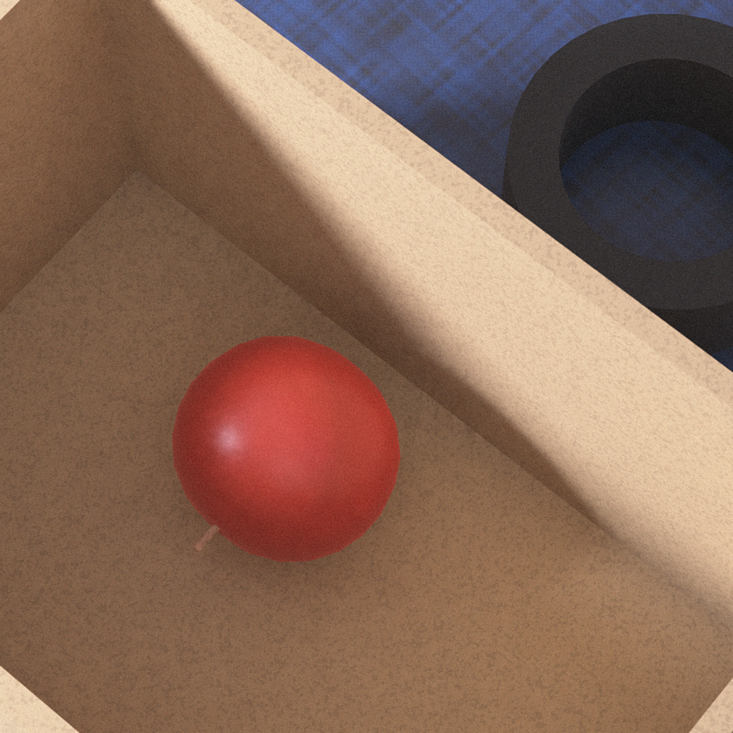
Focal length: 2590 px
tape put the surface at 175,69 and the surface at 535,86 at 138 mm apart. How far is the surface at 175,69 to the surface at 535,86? 138 mm
